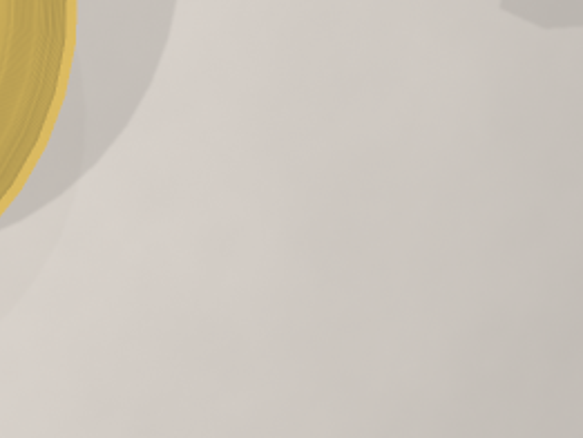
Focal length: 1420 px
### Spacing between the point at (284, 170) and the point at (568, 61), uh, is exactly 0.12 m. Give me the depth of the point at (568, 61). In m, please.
About 0.529 m.

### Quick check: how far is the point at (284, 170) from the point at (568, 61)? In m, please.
0.12 m.

